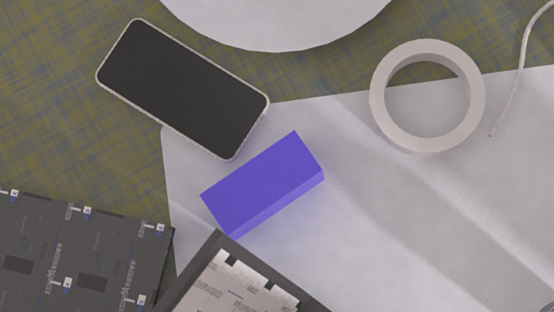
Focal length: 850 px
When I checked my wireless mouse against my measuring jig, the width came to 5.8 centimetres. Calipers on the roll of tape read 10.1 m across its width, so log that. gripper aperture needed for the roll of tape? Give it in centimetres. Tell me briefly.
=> About 10.1 centimetres, going by the photo. Is 10.1 m a typo?
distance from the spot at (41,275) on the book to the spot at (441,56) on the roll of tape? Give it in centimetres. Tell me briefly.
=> I'd say 39.8 centimetres.
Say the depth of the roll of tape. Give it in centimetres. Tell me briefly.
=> Depth: 74.8 centimetres.
